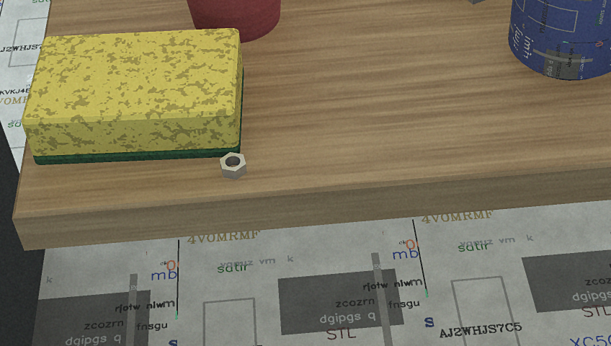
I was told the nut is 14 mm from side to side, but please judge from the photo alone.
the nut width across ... 13 mm
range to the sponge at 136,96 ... 532 mm
